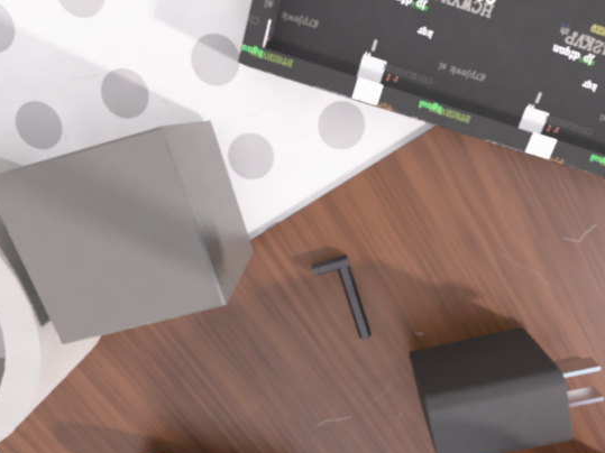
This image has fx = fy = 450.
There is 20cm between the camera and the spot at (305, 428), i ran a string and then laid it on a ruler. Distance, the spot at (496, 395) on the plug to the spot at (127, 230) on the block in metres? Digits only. 0.129
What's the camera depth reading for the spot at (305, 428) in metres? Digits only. 0.2
